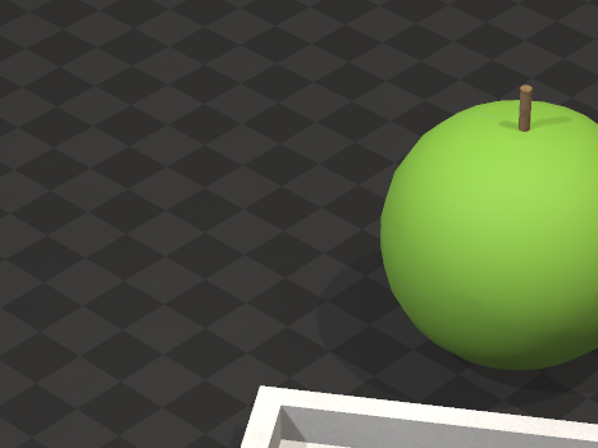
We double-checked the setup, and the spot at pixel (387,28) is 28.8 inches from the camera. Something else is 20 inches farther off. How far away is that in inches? 48.8 inches
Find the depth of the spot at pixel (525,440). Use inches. 22.7 inches
